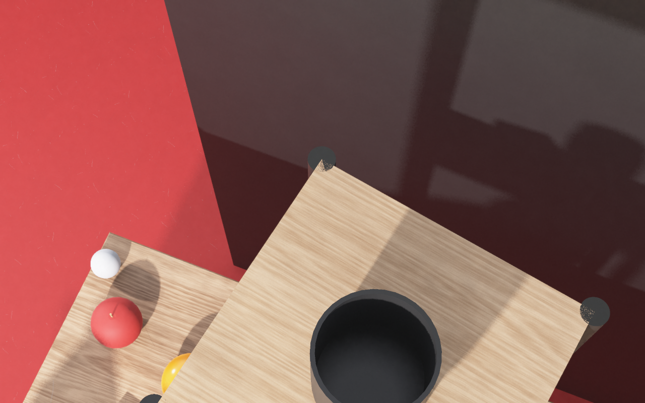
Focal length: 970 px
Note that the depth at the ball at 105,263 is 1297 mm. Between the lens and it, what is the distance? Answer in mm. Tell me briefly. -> The camera is 1297 mm from the ball at 105,263.
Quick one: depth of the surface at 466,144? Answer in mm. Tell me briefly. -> It's 1311 mm away.
